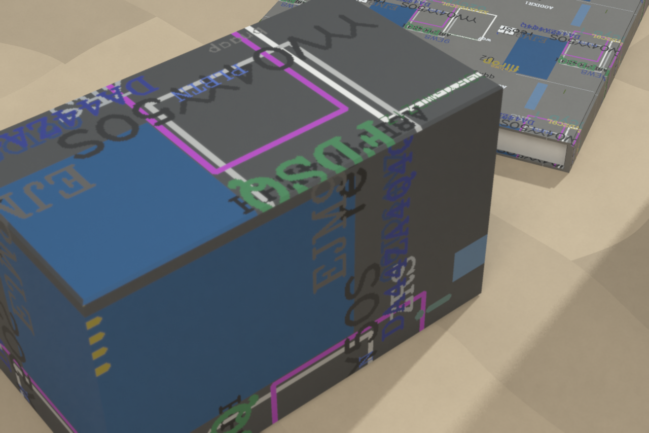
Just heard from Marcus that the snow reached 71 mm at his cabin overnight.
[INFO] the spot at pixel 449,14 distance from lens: 466 mm
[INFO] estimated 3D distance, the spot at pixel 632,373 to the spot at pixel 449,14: 183 mm
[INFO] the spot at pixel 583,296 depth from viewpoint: 362 mm
